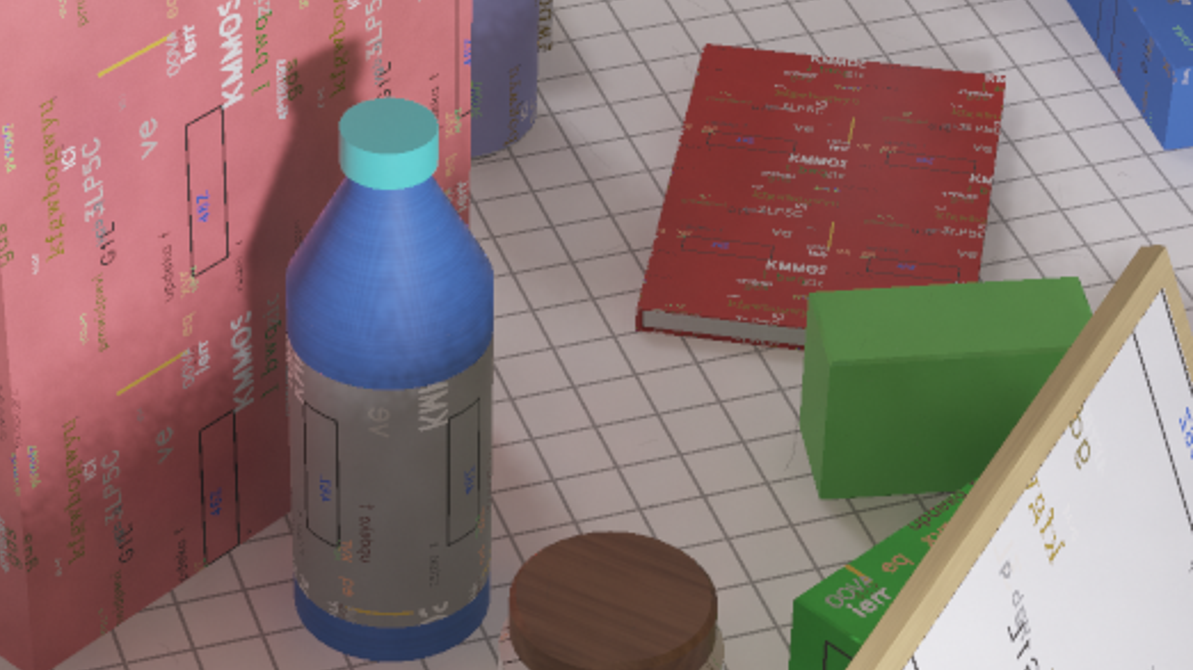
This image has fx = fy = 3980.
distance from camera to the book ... 148 centimetres
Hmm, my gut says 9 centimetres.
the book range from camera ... 148 centimetres
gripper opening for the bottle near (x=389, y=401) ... 6 centimetres
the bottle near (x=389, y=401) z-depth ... 123 centimetres
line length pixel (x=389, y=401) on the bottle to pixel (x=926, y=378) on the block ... 20 centimetres
